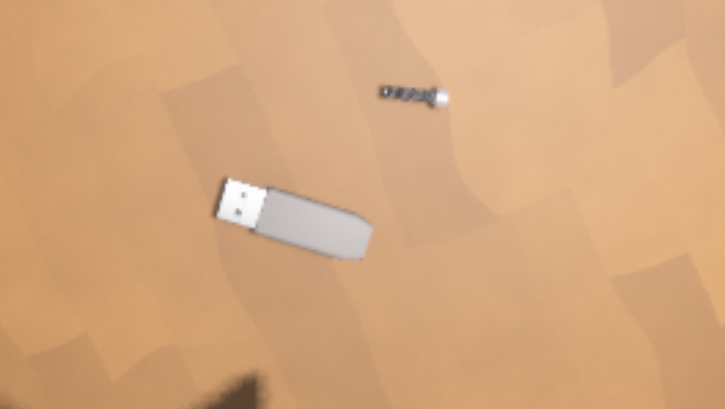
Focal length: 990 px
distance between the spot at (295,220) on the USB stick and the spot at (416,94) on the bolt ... 5 cm
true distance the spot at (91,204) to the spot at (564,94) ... 14.3 cm
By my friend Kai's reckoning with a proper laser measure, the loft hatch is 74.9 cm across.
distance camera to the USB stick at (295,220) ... 28.9 cm
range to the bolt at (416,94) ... 29 cm
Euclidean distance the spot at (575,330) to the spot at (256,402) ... 10.1 cm
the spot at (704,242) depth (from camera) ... 31.2 cm
